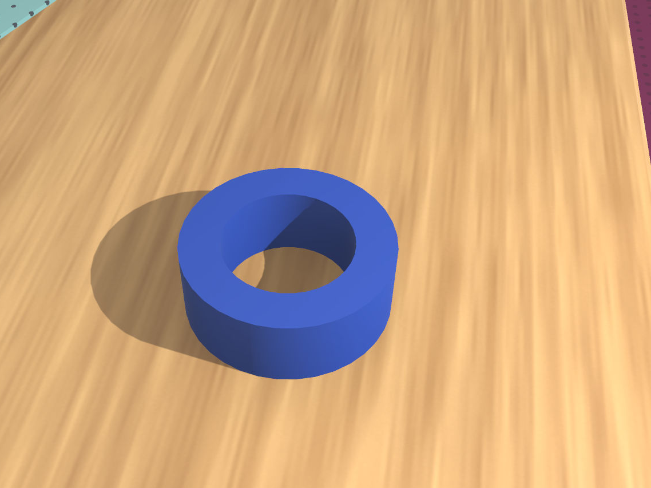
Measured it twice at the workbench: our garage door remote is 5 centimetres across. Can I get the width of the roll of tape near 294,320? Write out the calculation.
Distance ~ 19.6 cm
Endpoints: (180, 273), (395, 273)
Size in pixels = 395 - 180 = 215 px
Focal length ~ 870 px
Actual size = distance * size in pixels / focal length = 19.6 * 215 / 870 = 4.8 cm
